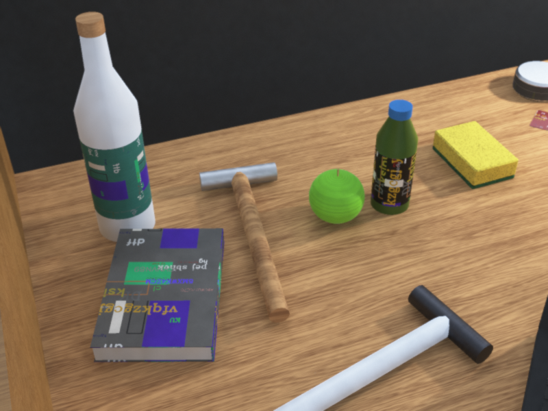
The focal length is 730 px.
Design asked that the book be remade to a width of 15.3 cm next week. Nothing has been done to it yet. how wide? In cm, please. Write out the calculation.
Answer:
Depth ≈ 85.8 cm
Endpoints: (103, 295), (219, 295)
Size in pixels = 219 - 103 = 116 px
Real size = depth * size in pixels / focal length = 85.8 * 116 / 730 = 13.6 cm
